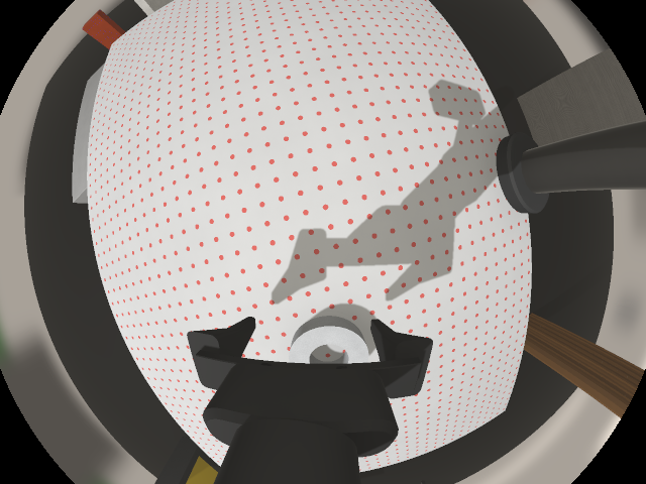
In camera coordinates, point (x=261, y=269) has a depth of 0.168 metres.
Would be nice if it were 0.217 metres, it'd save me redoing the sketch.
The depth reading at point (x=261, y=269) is 0.168 metres.
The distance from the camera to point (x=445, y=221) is 0.166 metres.
